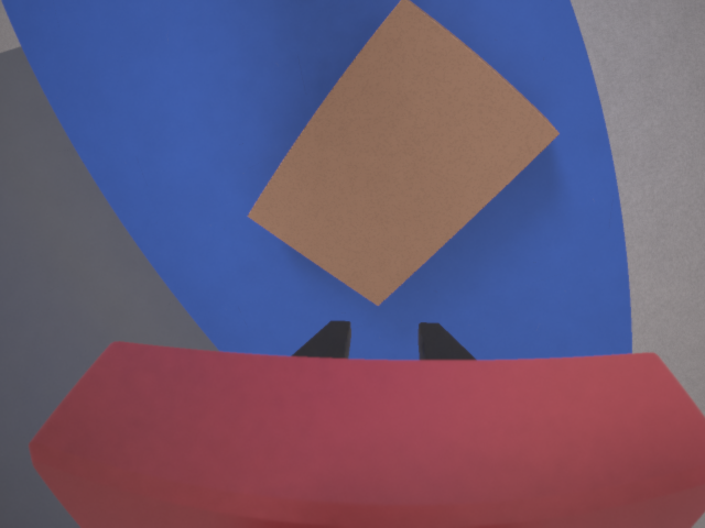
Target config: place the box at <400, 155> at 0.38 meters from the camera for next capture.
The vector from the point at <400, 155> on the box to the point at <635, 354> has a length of 0.259 meters.
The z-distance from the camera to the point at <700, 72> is 0.681 meters.
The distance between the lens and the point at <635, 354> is 0.071 meters.
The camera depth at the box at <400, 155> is 0.307 meters.
